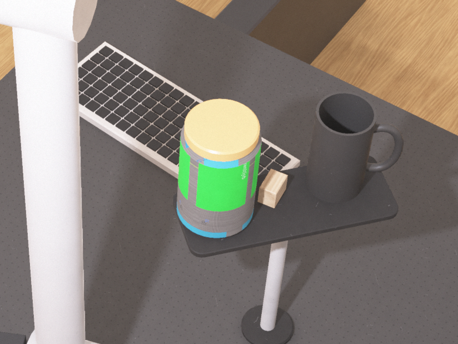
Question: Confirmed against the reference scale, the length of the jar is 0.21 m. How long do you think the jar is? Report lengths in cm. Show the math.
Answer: Real size ~ 21.0 cm, as given
No estimate is needed, so the answer is 21.0 cm.
